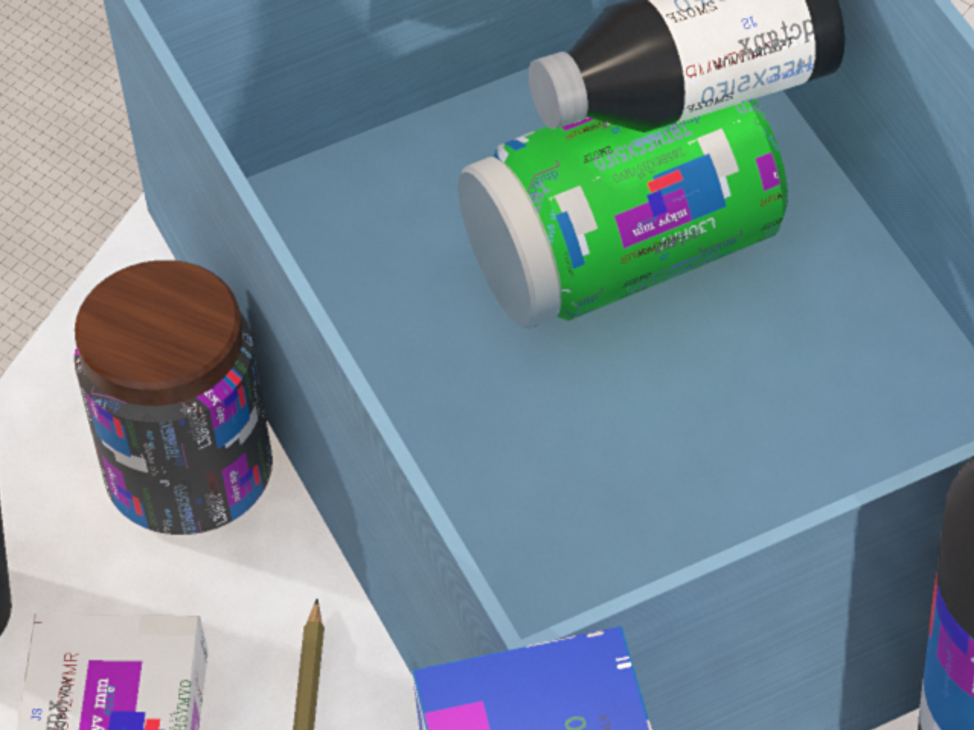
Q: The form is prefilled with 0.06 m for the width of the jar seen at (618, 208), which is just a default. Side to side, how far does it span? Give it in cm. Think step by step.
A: Distance ≈ 138.1 cm
Opposite edges: (594, 119), (659, 282)
Size in pixels = √((659 − 594)² + (282 − 119)²) = 175 px
Focal length ≈ 3160 px
True size = distance × size in pixels ÷ focal length = 138.1 × 175 ÷ 3160 = 7.6 cm
